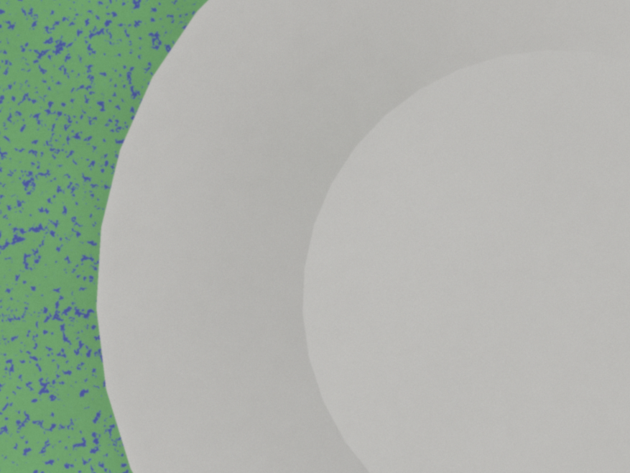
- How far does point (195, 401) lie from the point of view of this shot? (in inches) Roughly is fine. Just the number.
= 20
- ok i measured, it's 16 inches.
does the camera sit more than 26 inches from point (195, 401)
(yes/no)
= No.
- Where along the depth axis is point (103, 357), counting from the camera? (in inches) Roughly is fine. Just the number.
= 16
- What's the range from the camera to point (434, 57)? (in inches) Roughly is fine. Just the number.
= 17
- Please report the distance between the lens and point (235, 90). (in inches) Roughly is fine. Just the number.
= 16
